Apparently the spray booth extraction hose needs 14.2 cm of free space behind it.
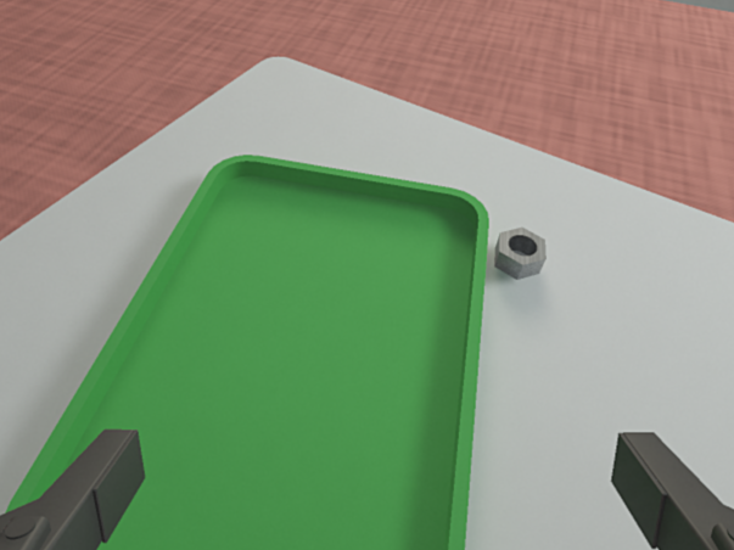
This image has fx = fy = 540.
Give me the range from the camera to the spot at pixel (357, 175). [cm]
25.1cm.
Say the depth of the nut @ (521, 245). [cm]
It's roughly 23.9cm from the lens.
